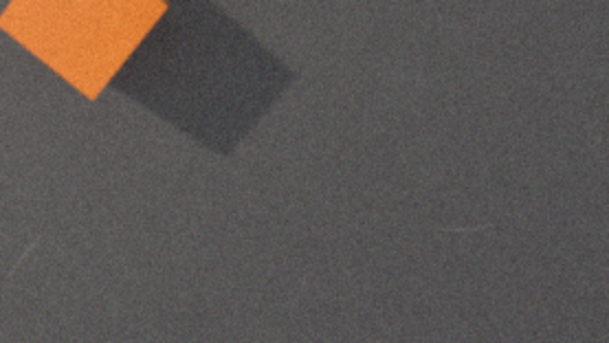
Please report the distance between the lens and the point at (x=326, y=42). 26.9 cm.
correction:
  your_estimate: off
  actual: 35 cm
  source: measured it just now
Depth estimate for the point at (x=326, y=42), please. 35 cm.
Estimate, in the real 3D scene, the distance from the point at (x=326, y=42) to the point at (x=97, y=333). 16.2 cm.
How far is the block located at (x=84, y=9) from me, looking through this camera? 29 cm.
